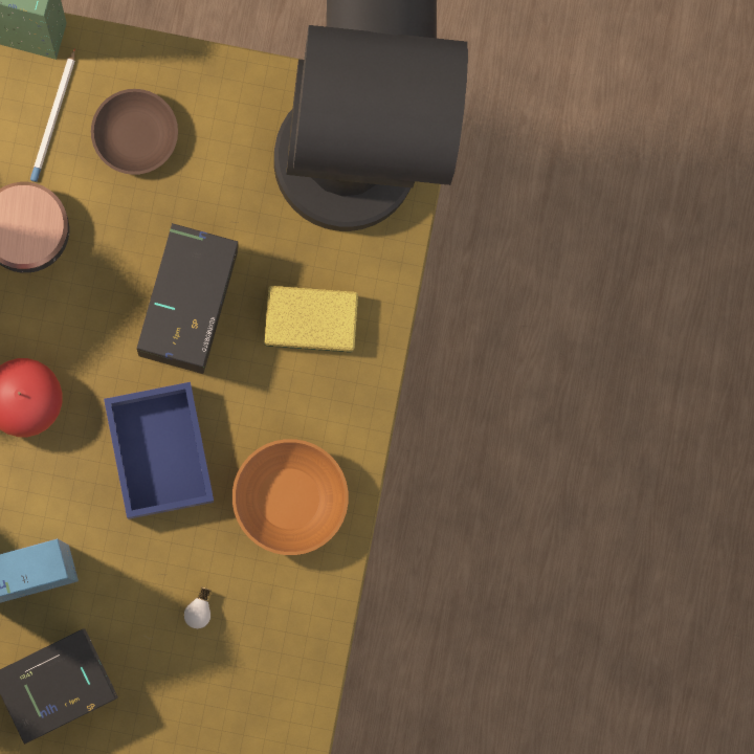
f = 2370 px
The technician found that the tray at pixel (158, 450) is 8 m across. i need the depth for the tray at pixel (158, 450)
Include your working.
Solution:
8 m can't be right, so I'll go by the picture.
Physical size ≈ 8.5 cm
Opposite edges: (115, 459), (201, 442)
Apparent size = √((201 - 115)² + (459 - 442)²) = 88 px
Depth = focal length × physical size / apparent size = 2370 × 8.5 / 88 = 228.9 cm
